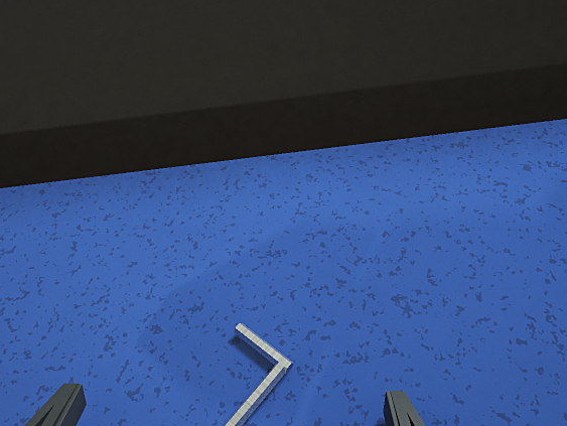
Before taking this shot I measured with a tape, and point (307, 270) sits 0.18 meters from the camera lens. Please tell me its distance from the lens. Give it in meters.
0.18 meters
